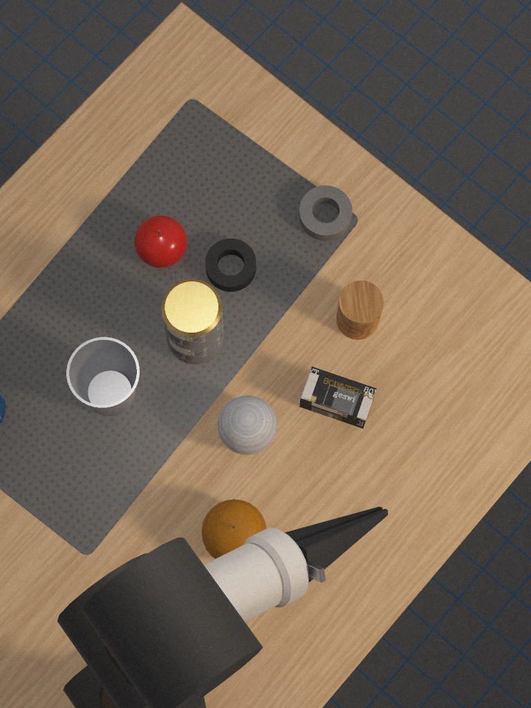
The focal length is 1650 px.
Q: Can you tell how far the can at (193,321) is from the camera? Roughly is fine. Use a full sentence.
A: The camera is separated from the can at (193,321) by 6 ft.
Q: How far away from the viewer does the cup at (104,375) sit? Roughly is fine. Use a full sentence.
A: The distance from the camera to the cup at (104,375) is 6 ft.
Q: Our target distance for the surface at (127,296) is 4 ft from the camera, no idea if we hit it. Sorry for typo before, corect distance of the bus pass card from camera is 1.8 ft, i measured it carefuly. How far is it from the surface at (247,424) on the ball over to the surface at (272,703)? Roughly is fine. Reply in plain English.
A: Straight-line distance, the surface at (247,424) on the ball to the surface at (272,703): 1 ft.
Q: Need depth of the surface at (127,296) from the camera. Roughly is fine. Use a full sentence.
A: The range from the camera to the surface at (127,296) is 6 ft.
